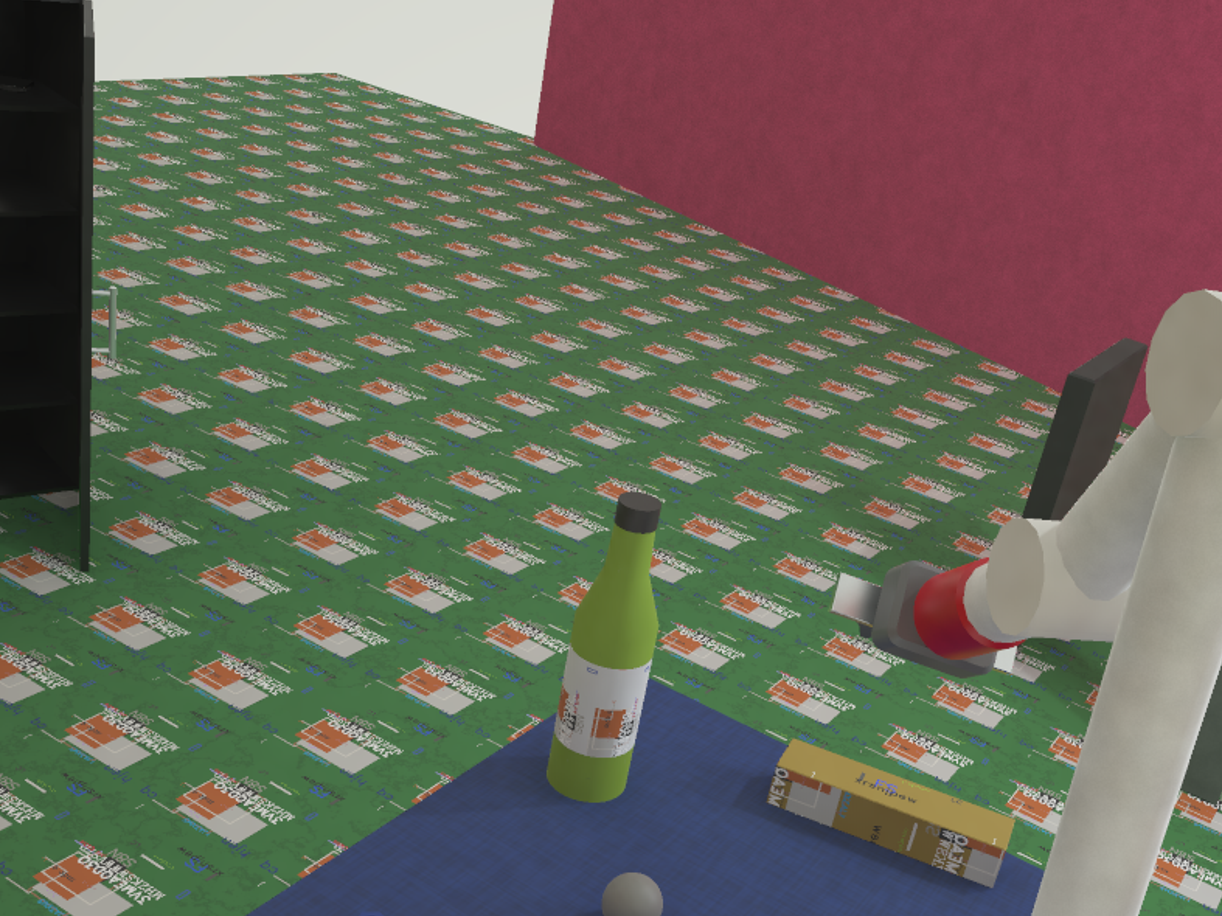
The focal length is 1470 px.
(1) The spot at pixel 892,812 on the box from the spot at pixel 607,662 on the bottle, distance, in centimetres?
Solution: 24.3 cm.
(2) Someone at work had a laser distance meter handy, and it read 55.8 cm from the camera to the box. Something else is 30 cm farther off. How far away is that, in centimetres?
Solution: 85.8 cm.
